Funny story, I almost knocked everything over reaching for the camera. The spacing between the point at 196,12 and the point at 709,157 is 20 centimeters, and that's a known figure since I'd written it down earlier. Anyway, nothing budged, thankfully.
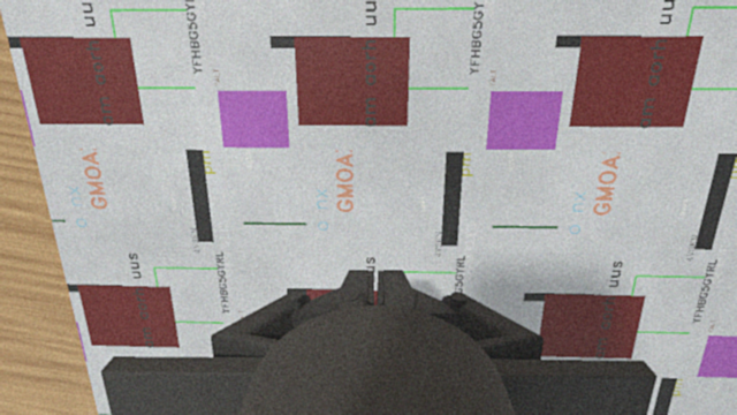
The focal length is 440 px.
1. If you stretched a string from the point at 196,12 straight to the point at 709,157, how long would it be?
20 centimeters
